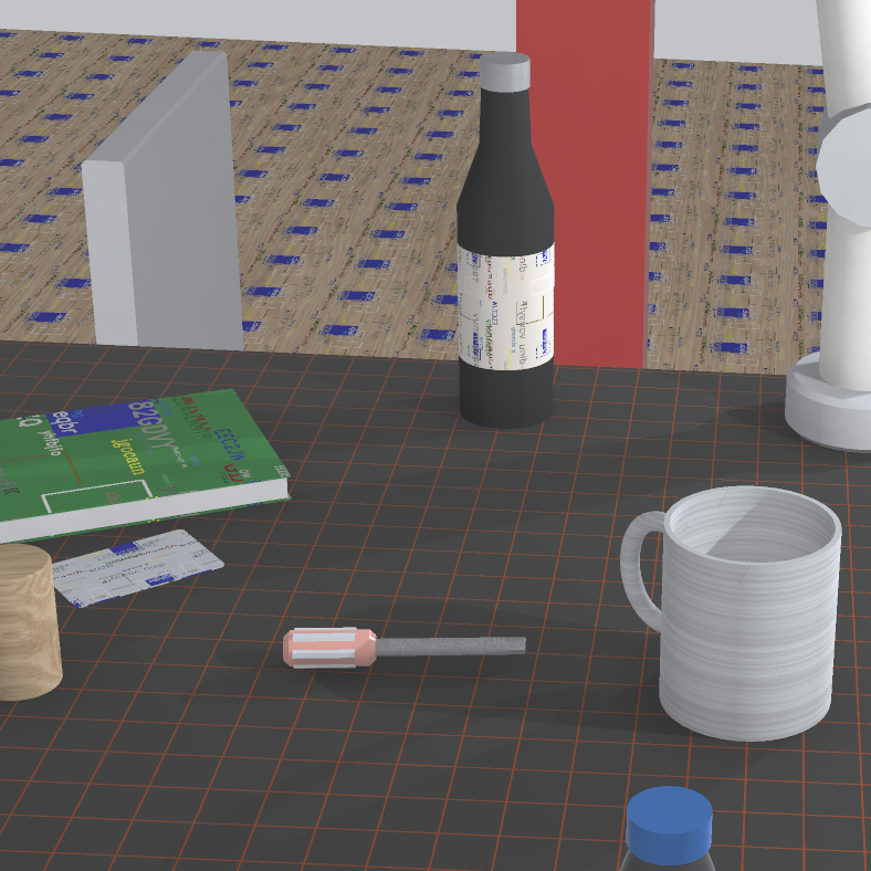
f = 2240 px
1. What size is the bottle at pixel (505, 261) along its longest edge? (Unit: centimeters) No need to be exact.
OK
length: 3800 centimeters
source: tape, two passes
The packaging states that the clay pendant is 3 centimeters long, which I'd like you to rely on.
Roughly 24 centimeters. The 3800 centimeters figure must have the wrong number or unit.
